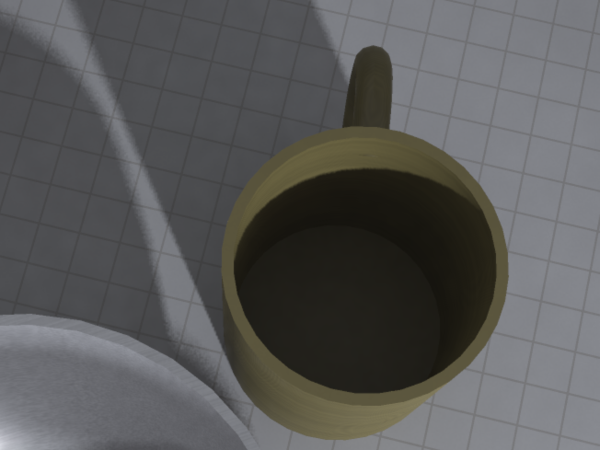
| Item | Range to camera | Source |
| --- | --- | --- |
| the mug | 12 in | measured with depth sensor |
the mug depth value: 12 in
